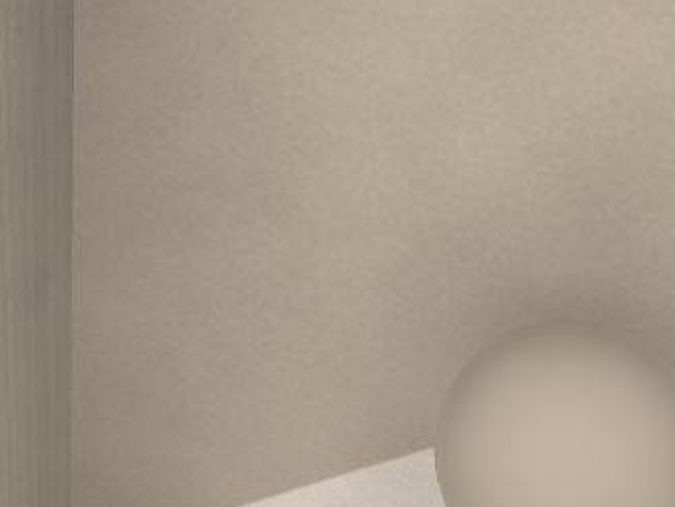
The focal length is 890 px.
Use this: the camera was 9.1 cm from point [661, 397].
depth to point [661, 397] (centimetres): 9.1
